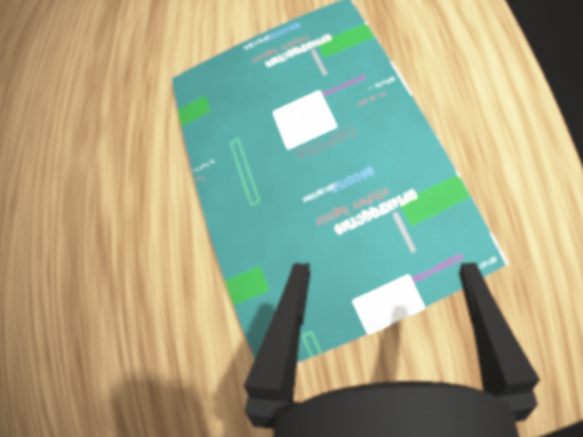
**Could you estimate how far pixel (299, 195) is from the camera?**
25 cm.

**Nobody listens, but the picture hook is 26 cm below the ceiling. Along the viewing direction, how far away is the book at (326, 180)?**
25 cm.

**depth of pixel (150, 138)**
31 cm.

